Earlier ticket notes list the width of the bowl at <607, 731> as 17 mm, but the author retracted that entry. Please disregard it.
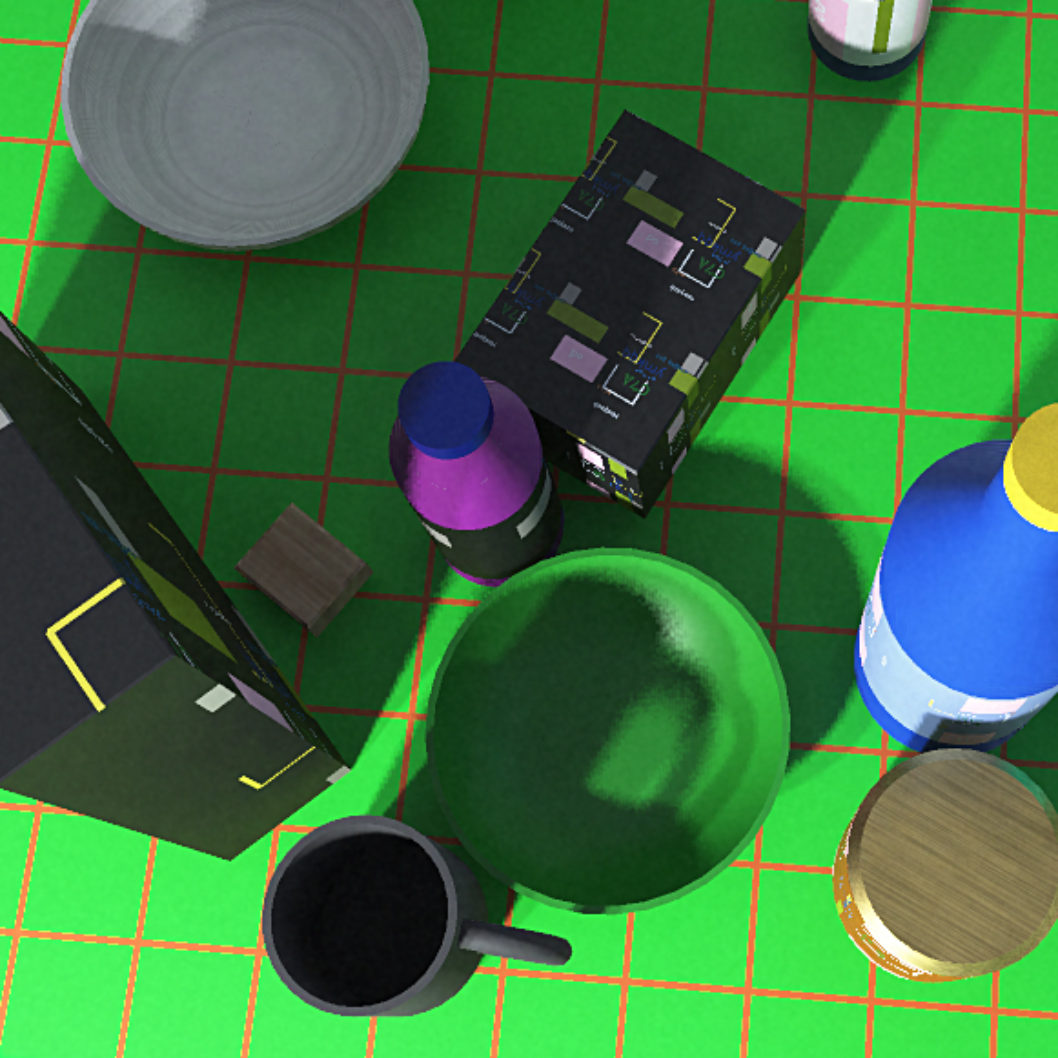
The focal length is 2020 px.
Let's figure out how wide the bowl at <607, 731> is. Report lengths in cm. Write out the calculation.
Distance ≈ 75.8 cm
Edge pixels: (427, 731), (789, 731)
Apparent size = 789 − 427 = 362 px
Physical size = distance × apparent size / focal length = 75.8 × 362 / 2020 = 13.6 cm
